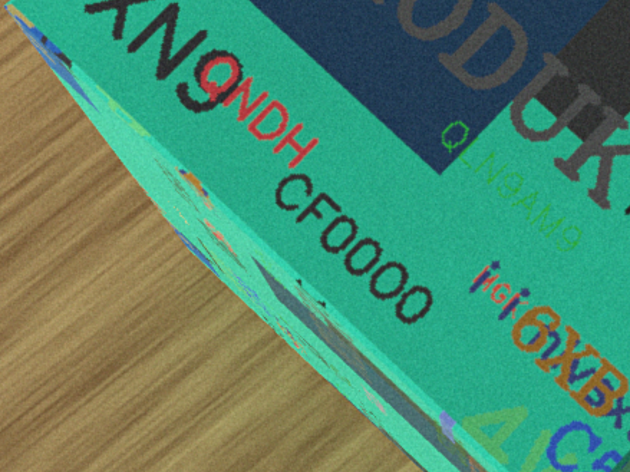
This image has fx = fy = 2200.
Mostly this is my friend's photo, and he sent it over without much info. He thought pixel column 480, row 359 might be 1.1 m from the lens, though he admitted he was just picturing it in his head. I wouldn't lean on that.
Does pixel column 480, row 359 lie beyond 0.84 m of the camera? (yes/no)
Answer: no
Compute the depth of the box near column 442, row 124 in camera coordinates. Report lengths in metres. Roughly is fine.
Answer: 0.26 m, roughly.
